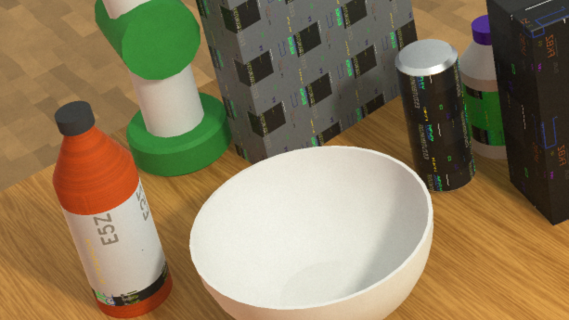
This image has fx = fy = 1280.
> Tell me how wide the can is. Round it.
~5 cm
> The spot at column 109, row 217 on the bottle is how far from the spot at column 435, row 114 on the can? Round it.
~29 cm
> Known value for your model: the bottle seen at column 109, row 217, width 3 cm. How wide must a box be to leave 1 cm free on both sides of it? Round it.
5 cm
